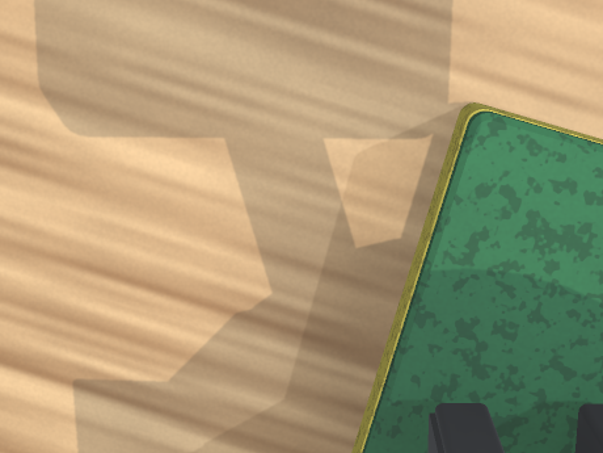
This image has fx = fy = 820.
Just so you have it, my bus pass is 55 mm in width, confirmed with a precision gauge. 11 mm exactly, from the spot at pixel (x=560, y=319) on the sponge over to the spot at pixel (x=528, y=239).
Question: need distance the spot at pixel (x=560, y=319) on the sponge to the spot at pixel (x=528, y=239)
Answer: 11 mm

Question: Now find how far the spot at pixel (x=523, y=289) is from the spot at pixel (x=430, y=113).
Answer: 30 mm

